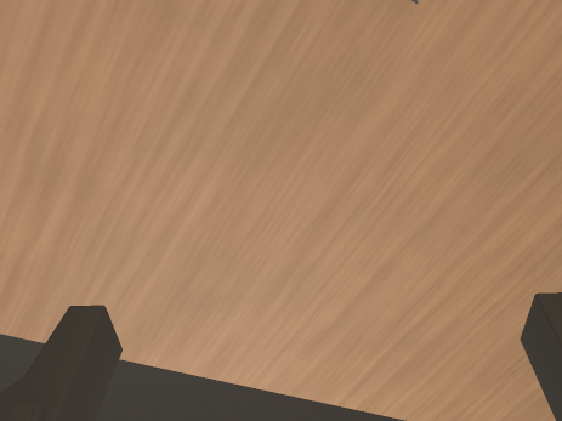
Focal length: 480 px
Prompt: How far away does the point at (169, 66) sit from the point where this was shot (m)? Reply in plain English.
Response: The depth is 0.196 meters.

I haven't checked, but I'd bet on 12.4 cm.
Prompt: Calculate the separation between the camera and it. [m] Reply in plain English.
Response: 0.196 meters.

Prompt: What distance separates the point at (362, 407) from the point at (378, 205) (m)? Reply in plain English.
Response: 0.179 meters

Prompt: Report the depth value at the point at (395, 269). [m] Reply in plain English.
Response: About 0.281 meters.

